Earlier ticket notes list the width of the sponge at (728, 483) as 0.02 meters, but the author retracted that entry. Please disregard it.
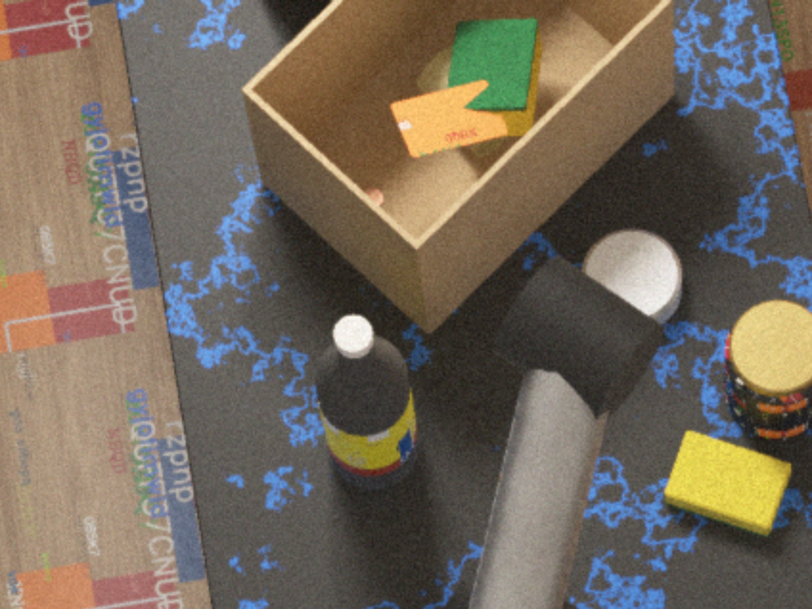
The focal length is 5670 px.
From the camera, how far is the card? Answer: about 4.71 meters
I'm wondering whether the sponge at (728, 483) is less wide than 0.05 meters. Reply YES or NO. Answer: NO
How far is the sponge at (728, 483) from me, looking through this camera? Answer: about 4.72 meters
